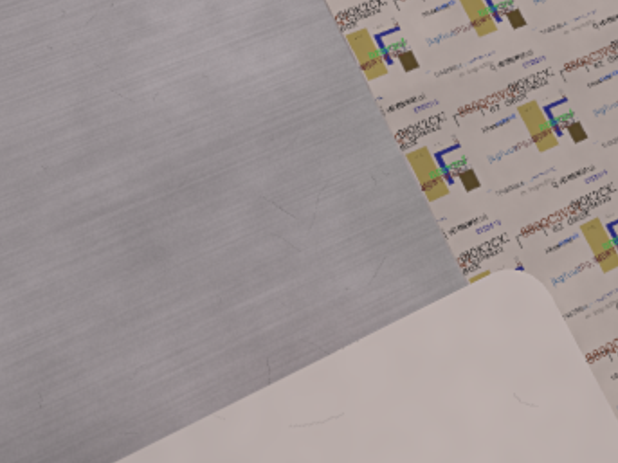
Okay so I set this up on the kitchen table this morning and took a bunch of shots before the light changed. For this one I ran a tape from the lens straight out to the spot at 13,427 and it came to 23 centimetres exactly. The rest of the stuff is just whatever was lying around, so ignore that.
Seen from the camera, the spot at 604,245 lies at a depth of 119 centimetres.
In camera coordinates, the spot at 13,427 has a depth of 23 centimetres.
